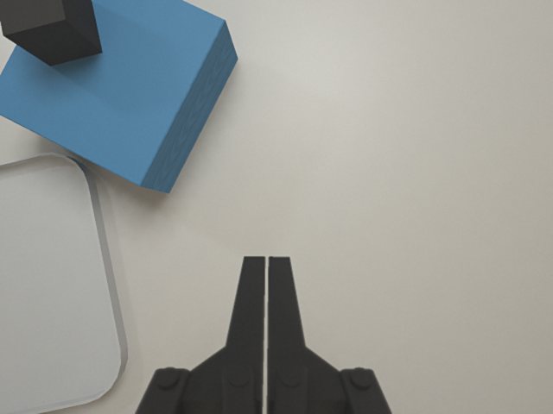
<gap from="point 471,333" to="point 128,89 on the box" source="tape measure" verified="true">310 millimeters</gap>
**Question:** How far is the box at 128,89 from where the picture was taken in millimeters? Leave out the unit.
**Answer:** 228

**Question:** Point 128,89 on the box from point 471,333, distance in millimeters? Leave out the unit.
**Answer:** 310

